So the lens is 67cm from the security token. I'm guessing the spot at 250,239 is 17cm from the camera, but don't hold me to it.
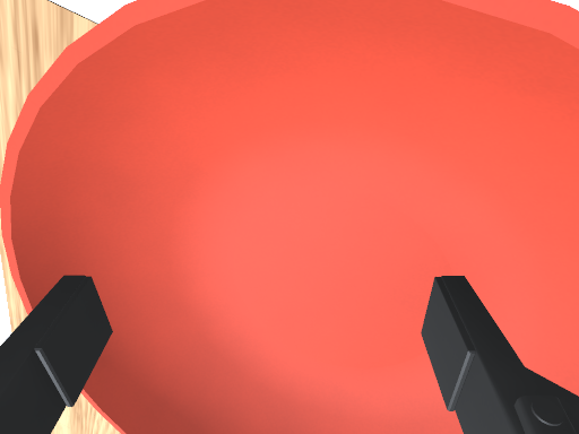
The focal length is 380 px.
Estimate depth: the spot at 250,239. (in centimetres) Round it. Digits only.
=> 12
